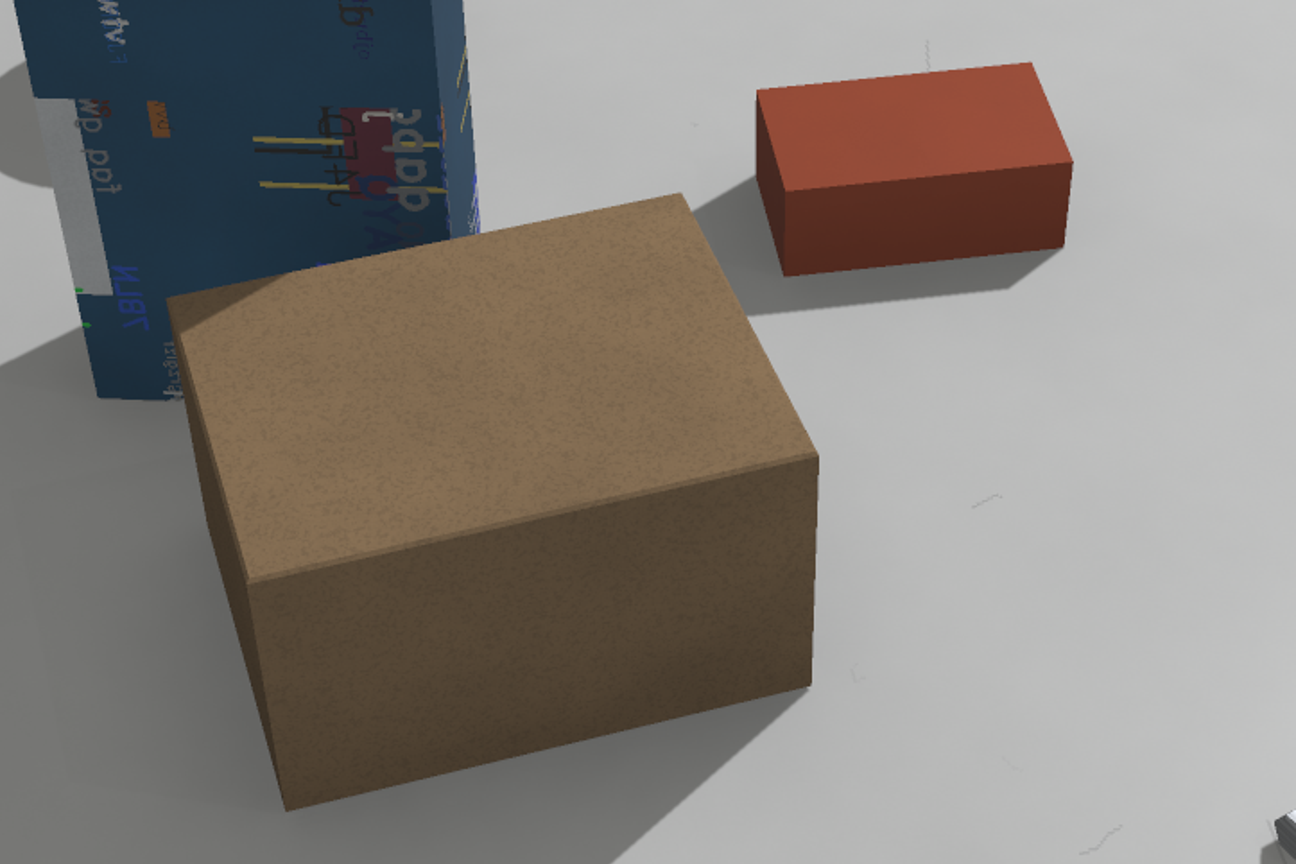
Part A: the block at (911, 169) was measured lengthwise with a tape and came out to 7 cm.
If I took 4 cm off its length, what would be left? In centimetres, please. 3 cm.
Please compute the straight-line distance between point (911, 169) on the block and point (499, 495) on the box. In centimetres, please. 17 cm.
